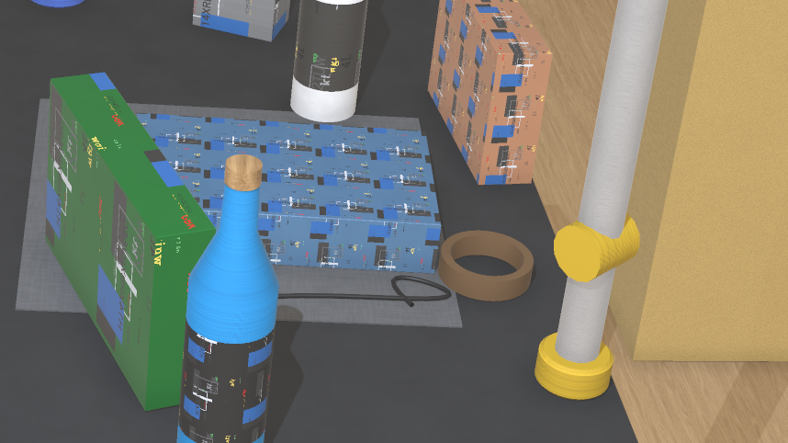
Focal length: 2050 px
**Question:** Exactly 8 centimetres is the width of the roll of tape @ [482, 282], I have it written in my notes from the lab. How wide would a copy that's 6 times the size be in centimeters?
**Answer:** 48 centimeters.

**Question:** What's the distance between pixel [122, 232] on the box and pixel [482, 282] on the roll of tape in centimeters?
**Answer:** 35 centimeters.

